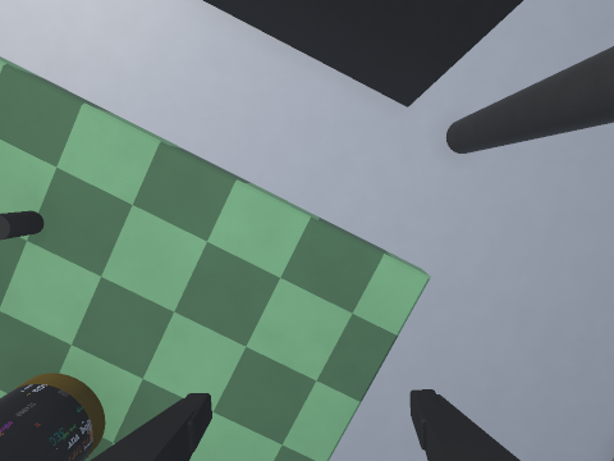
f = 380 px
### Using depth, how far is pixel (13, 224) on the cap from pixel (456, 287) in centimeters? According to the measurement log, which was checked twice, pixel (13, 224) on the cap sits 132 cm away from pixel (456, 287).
132 cm

